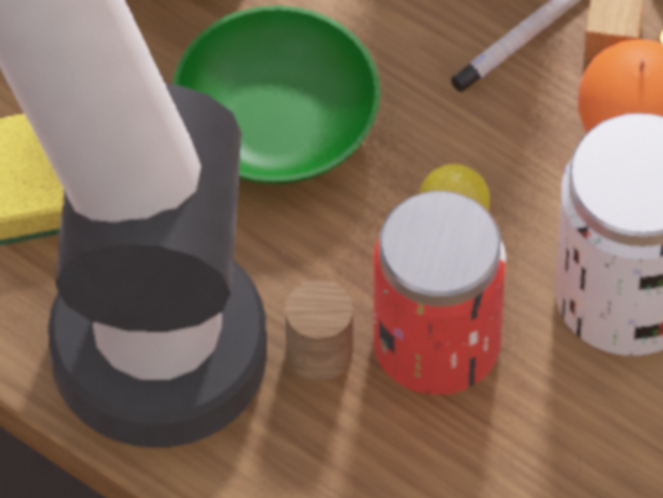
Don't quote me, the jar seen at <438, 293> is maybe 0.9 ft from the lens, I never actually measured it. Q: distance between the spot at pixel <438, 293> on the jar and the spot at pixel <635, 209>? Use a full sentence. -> The 3D distance between the spot at pixel <438, 293> on the jar and the spot at pixel <635, 209> comes to 0.4 ft.
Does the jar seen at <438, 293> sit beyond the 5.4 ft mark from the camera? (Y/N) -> Y
